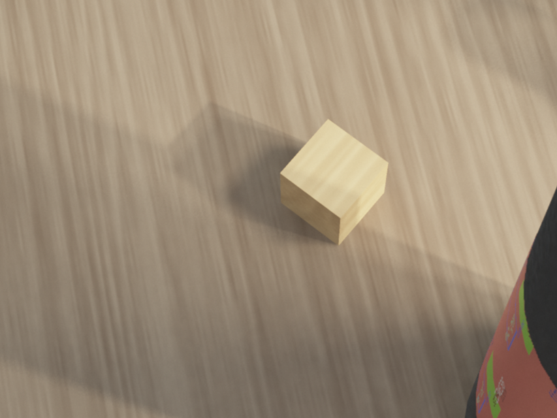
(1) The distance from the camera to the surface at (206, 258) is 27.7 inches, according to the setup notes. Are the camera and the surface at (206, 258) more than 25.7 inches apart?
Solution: Yes
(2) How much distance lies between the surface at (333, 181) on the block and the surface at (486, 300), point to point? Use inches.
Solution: Approx. 3.7 inches
